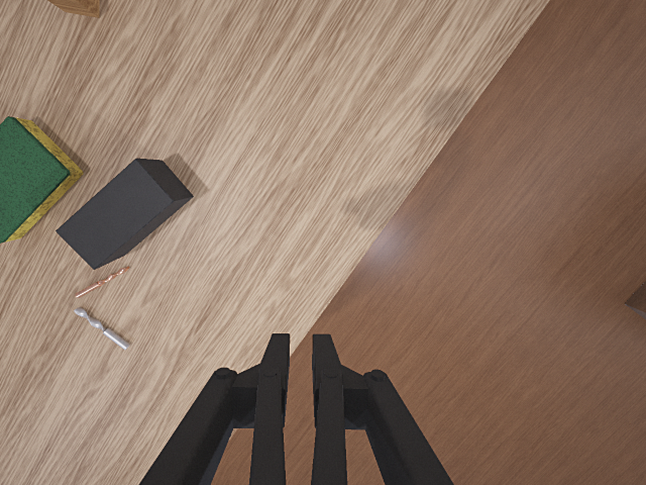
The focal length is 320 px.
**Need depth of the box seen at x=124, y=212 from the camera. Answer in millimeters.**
263 mm

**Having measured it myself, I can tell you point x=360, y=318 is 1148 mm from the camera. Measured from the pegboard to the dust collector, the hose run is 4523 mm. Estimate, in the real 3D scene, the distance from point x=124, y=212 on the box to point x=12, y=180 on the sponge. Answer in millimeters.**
119 mm

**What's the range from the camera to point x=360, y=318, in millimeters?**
1148 mm

